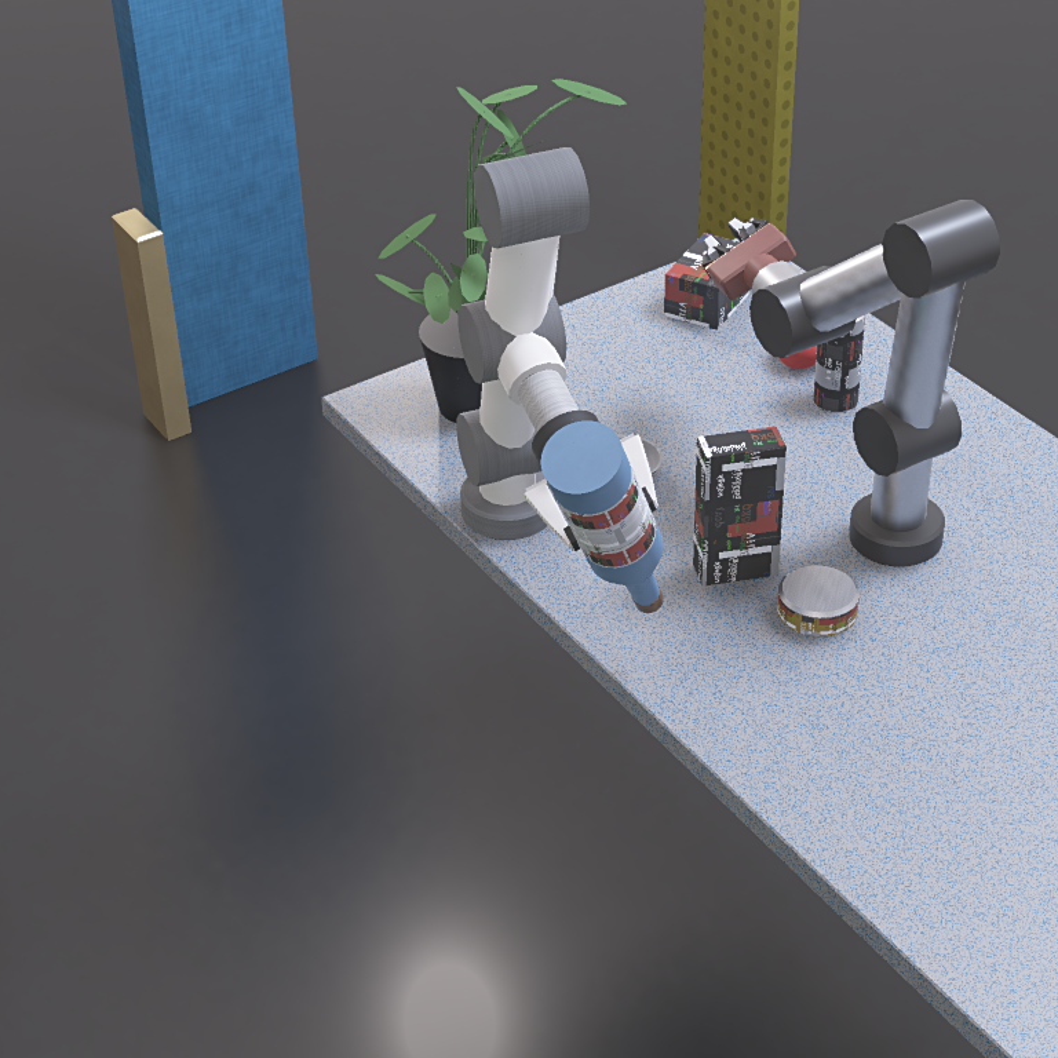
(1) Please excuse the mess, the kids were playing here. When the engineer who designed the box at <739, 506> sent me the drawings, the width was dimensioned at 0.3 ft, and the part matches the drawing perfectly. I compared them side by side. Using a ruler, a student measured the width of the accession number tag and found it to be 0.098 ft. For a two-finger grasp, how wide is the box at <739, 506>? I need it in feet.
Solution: 0.3 ft
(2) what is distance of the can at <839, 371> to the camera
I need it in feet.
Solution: around 8.2 ft
